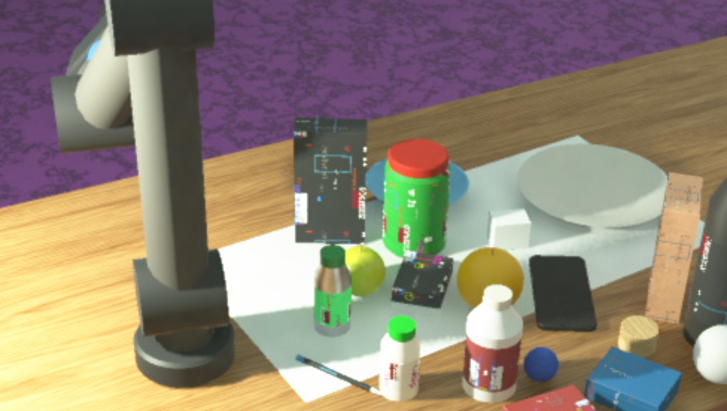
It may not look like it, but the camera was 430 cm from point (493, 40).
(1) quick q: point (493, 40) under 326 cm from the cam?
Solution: nope
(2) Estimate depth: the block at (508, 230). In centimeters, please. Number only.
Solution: 177
